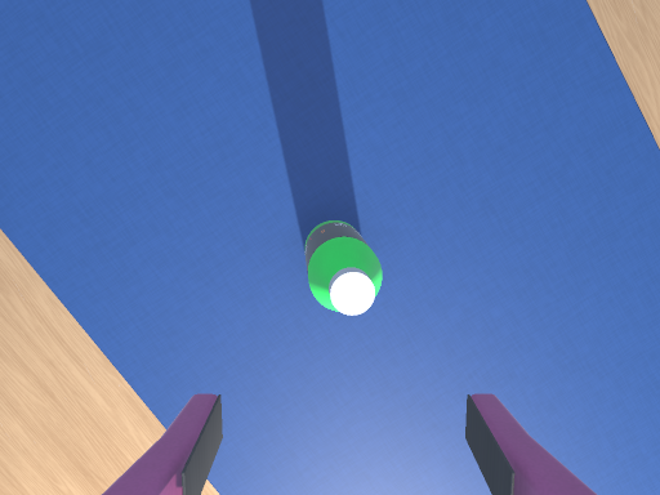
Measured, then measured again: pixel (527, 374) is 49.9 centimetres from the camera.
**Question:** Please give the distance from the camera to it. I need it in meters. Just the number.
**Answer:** 0.499

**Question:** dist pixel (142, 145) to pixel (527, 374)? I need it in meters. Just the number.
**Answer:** 0.412

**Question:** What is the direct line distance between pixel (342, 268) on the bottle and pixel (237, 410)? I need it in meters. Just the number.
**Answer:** 0.224

